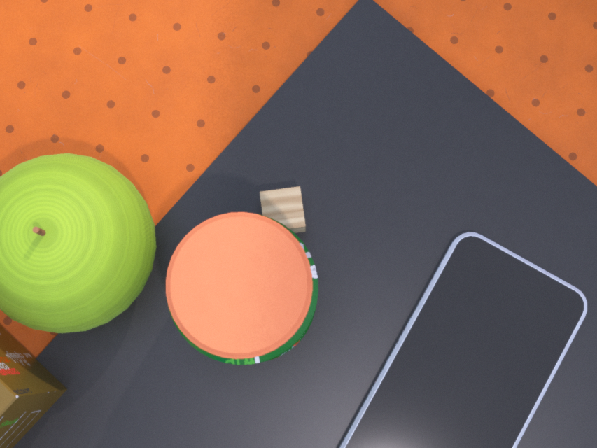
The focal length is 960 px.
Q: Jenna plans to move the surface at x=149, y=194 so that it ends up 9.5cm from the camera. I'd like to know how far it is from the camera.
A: About 46.8cm.
